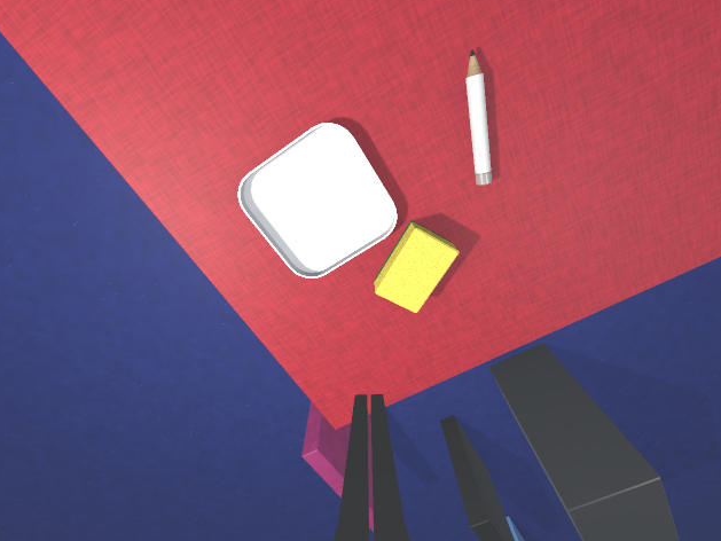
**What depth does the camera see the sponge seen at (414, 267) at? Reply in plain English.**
The camera sees the sponge seen at (414, 267) at a depth of 38.3 centimeters.

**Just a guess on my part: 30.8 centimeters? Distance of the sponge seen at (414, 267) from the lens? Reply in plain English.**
The camera sees the sponge seen at (414, 267) at a depth of 38.3 centimeters.

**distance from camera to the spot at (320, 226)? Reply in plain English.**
The camera is separated from the spot at (320, 226) by 39.6 centimeters.

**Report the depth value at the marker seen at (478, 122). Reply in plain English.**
The camera is separated from the marker seen at (478, 122) by 33.8 centimeters.

